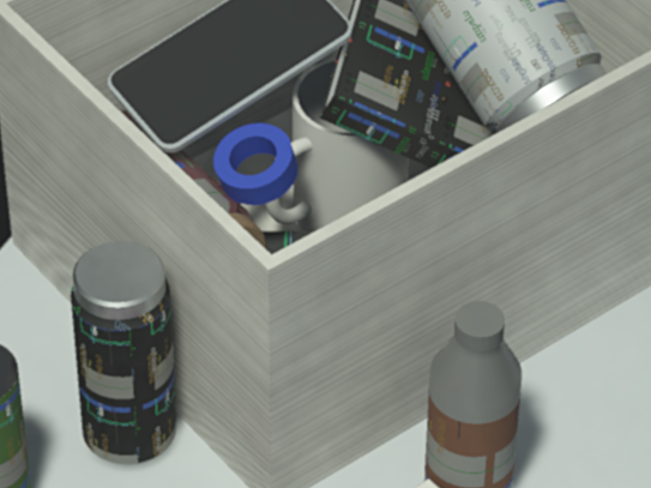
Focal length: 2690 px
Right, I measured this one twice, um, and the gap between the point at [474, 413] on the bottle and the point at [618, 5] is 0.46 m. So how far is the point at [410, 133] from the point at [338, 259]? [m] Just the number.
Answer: 0.26
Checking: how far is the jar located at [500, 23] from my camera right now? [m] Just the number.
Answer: 2.21
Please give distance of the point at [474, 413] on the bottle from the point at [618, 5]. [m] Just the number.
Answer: 0.46
